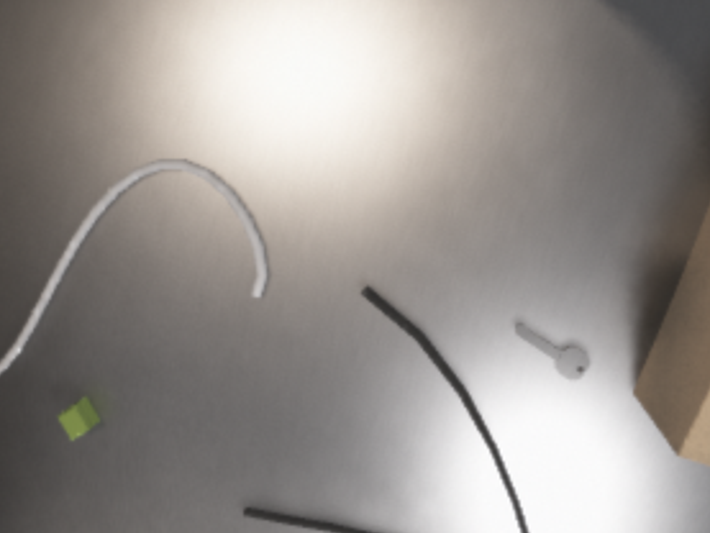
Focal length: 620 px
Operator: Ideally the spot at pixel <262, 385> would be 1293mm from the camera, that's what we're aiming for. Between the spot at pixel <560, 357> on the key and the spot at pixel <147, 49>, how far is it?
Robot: approximately 308mm
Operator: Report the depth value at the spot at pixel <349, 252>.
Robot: approximately 352mm
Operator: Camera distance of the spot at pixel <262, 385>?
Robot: approximately 375mm
